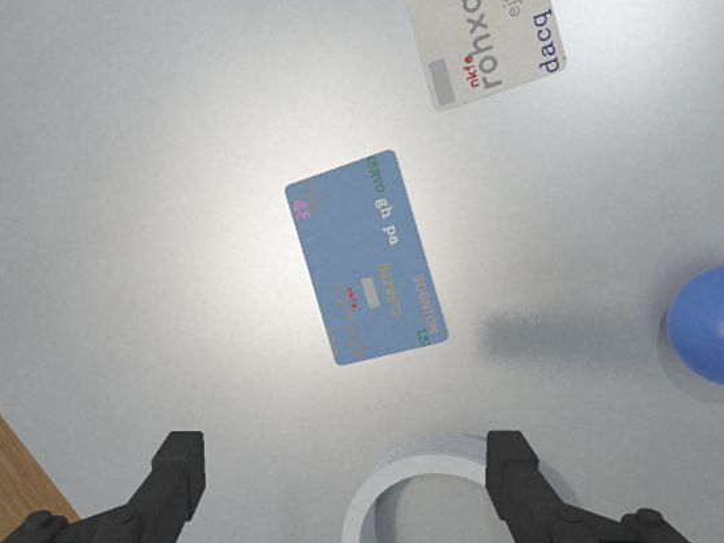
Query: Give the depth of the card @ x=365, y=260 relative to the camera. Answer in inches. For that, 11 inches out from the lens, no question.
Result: 11
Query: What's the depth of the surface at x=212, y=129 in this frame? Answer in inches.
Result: 11.6
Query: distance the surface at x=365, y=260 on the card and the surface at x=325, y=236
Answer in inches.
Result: 0.8
